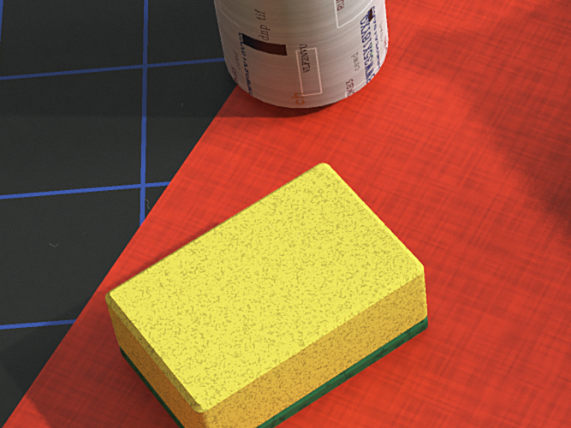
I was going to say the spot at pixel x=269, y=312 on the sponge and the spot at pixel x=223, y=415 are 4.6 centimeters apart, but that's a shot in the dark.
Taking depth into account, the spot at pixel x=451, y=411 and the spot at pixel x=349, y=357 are 3.9 centimeters apart.
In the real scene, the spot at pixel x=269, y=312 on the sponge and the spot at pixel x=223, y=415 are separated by 3.8 centimeters, point to point.
